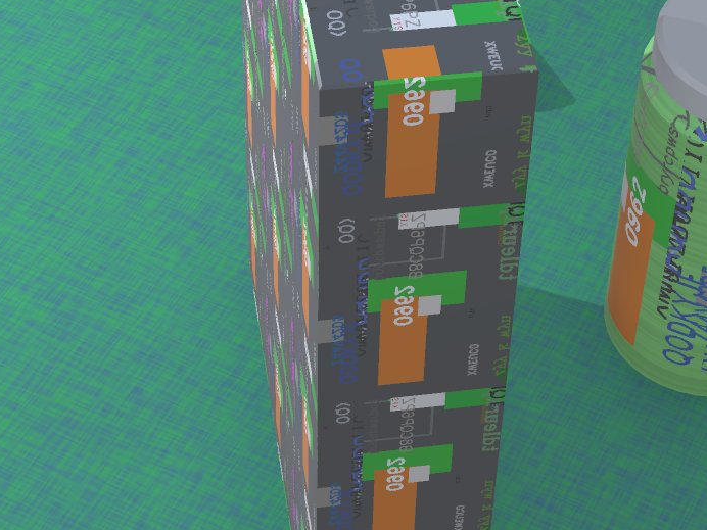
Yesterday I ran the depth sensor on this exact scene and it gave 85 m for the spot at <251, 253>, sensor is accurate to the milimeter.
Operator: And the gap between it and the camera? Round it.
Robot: 85 m can't be right. It looks like about 85 centimeters.
